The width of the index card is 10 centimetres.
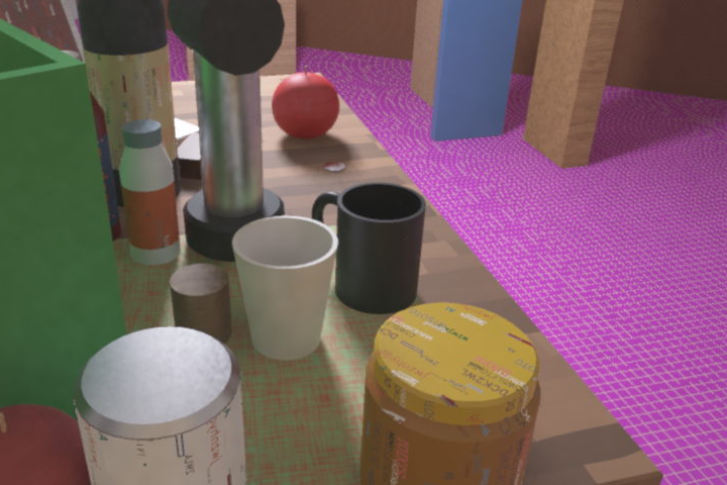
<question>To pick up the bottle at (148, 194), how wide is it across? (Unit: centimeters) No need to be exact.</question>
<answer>4 centimetres</answer>
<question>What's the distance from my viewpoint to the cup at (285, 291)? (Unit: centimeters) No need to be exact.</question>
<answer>46 centimetres</answer>
